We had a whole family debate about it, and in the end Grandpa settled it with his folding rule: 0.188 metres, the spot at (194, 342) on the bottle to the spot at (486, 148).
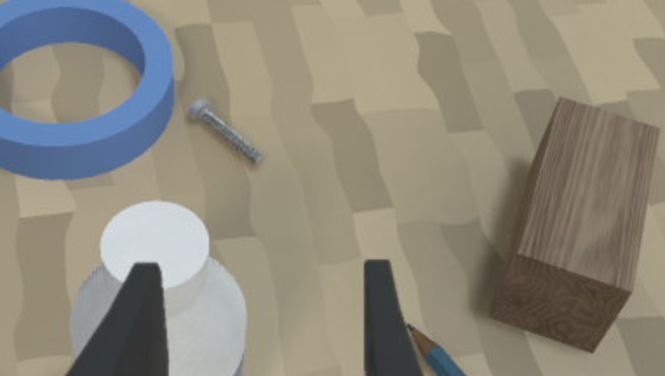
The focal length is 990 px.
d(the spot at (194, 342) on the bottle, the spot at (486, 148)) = 0.188 metres
